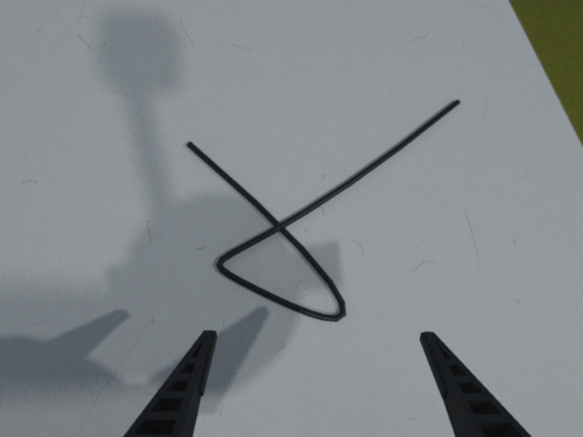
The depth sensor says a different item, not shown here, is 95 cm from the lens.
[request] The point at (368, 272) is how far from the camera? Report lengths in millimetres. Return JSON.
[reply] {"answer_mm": 223}
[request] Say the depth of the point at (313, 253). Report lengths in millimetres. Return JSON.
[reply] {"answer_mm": 219}
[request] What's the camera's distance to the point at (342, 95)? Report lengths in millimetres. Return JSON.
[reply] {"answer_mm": 249}
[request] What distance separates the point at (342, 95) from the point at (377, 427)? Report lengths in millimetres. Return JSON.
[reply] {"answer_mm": 210}
